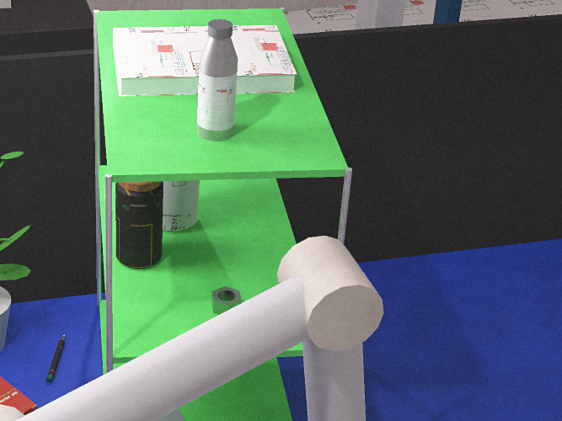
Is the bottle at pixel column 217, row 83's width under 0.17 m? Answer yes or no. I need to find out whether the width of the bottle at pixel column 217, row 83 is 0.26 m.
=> yes
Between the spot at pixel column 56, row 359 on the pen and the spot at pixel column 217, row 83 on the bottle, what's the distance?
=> approx. 0.72 m
